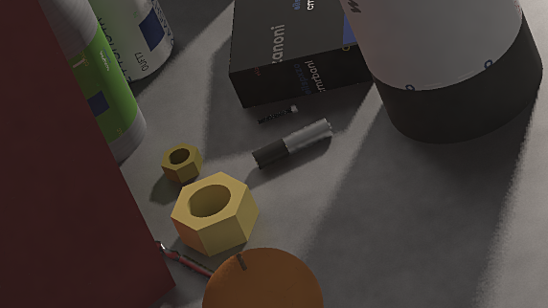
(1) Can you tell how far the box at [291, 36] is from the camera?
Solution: Looks like 216 cm.
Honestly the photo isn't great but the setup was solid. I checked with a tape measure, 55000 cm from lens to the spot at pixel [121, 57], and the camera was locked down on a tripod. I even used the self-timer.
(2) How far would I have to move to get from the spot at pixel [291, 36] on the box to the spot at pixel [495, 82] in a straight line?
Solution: Close to 14 cm.
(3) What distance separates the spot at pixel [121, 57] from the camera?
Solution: Roughly 220 cm. The 55000 cm figure must have the wrong number or unit.
